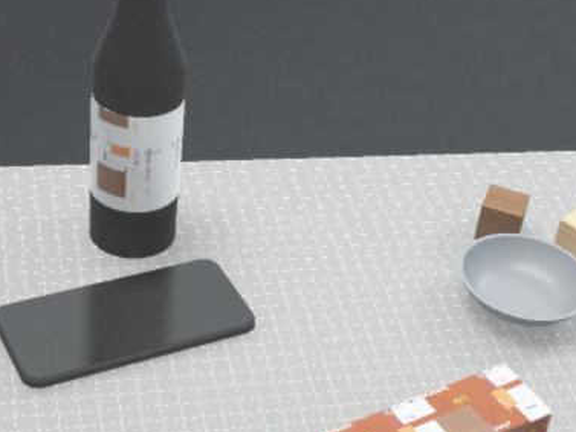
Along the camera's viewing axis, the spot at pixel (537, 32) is 2.88 meters out.
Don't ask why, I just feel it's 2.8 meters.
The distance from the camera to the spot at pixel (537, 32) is 2.88 meters.
